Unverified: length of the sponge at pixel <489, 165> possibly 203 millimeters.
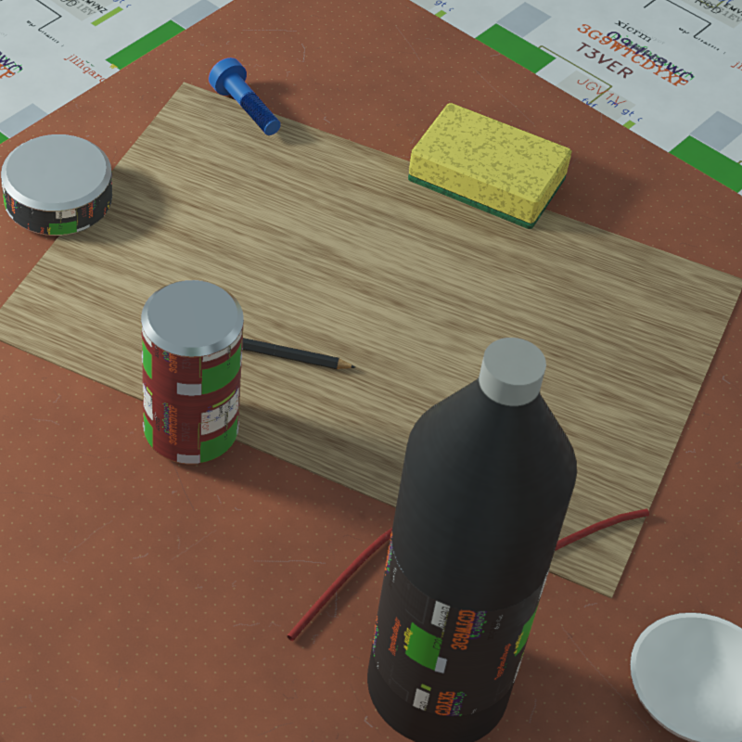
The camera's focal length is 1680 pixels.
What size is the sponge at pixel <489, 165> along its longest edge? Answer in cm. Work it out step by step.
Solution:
Depth: about 131.0 cm
Endpoints: (422, 138), (555, 191)
Size in the image = sqrt((555 - 422)^2 + (191 - 138)^2) = 143 px
True size = depth * size in the image / focal length = 131.0 * 143 / 1680 = 11.2 cm
